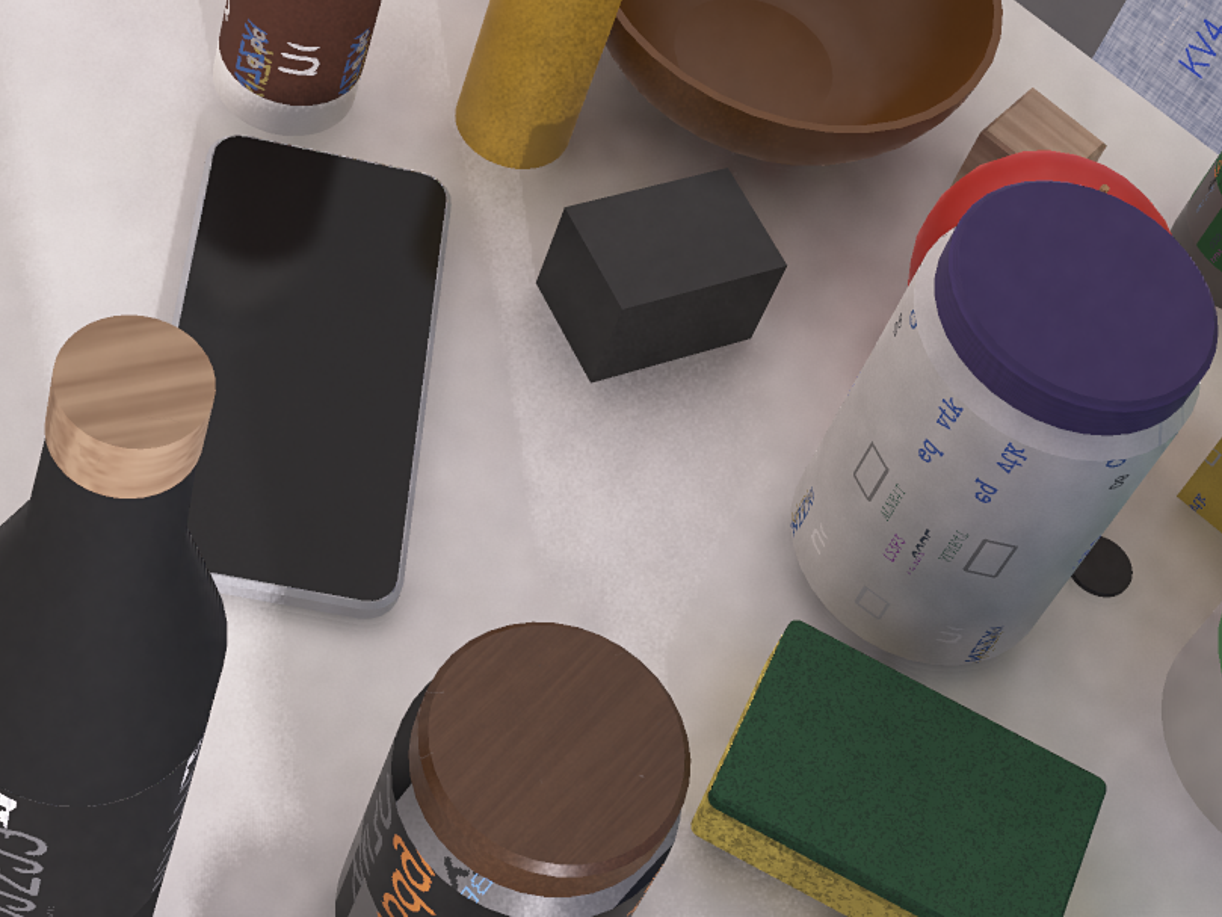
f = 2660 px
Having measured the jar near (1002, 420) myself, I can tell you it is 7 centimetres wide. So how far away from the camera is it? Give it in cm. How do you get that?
True size ≈ 7.0 cm, as given
Edges: (881, 335), (1119, 511)
Size in pixels = √((1119 − 881)² + (511 − 335)²) = 296 px
Depth = focal length × true size / size in pixels = 2660 × 7.0 / 296 = 62.9 cm
